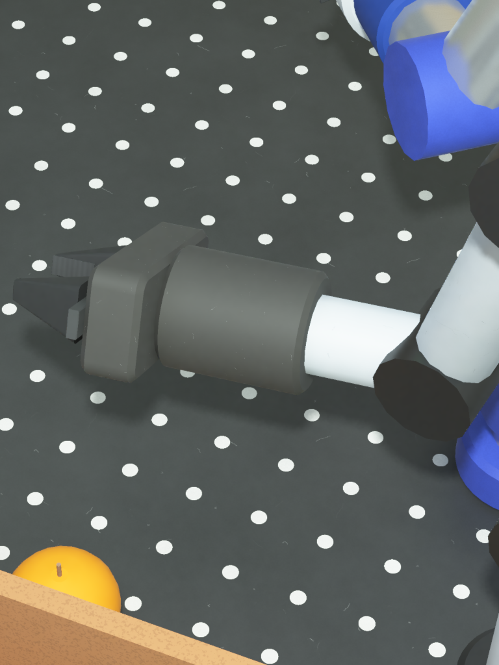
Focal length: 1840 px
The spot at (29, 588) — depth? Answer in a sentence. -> Its depth is about 91.9 cm.
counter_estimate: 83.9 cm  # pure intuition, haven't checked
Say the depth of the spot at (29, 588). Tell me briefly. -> About 91.9 cm from the camera.
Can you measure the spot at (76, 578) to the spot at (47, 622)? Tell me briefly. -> Straight line: 7.9 cm.
